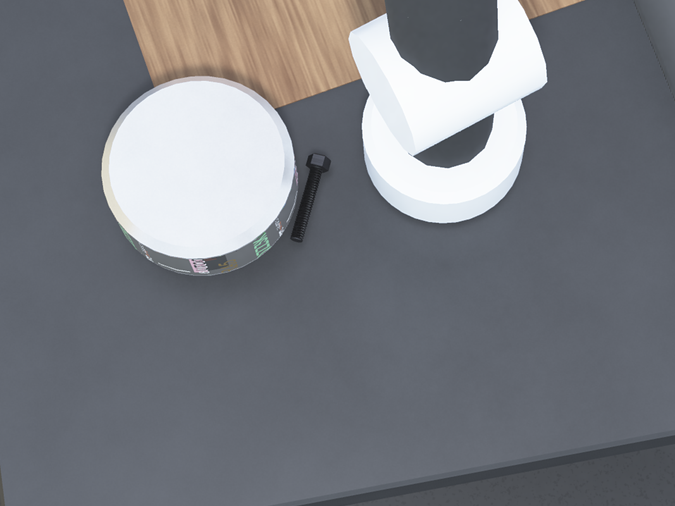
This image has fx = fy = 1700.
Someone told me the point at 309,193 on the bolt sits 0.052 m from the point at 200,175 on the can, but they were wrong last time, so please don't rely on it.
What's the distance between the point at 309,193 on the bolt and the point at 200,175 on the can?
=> 0.054 m.
